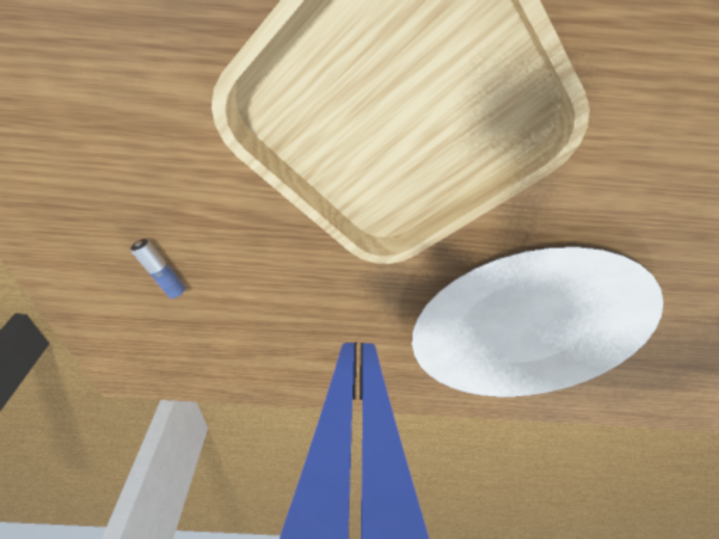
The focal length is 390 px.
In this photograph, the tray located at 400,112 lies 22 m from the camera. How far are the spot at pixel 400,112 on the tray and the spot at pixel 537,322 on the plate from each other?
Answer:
About 21.6 cm.
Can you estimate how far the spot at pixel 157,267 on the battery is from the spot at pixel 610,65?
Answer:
Close to 30.6 cm.
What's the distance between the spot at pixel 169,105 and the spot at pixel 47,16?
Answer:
6.2 cm or so.
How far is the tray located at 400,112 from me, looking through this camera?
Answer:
Roughly 21.6 cm. The 22 m figure must have the wrong number or unit.
